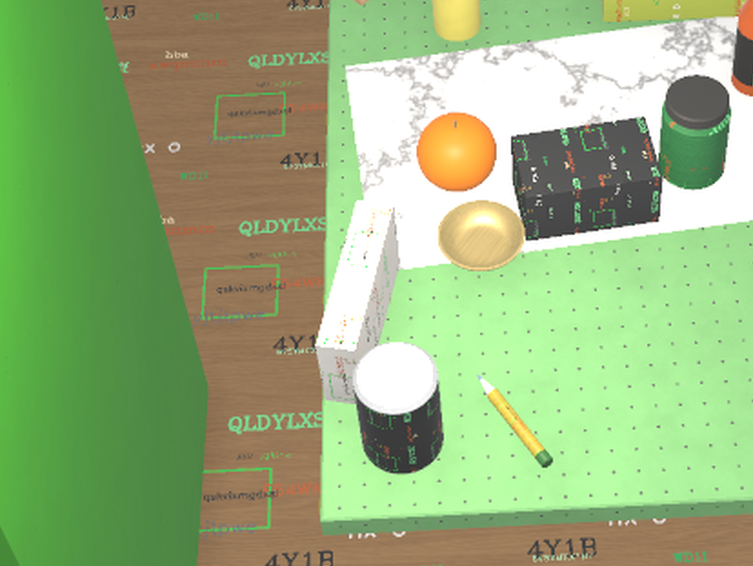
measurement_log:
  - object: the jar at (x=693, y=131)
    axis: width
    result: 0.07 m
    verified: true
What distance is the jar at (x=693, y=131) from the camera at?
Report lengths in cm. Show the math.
True size = 7.0 cm, as given
Opposite edges: (660, 128), (729, 135)
Size in the image = √((729 - 660)² + (135 - 128)²) = 69 px
Focal length ≈ 1770 px
Distance = focal length × true size / size in the image = 1770 × 7.0 / 69 = 179.6 cm
